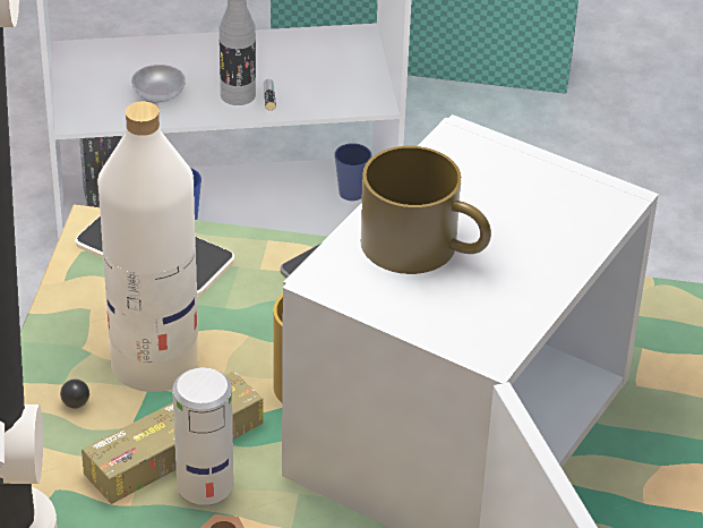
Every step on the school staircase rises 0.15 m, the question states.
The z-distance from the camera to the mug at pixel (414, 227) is 1.75 m.
